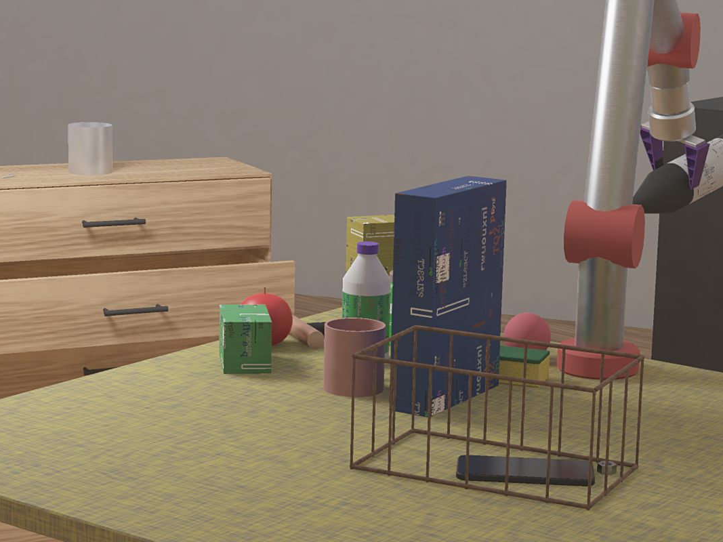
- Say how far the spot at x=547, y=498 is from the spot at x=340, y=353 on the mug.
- 48 cm
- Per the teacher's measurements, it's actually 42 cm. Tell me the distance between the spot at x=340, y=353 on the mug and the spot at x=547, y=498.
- 42 cm
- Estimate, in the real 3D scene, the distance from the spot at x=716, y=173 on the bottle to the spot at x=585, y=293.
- 53 cm
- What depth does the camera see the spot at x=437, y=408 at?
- 201 cm
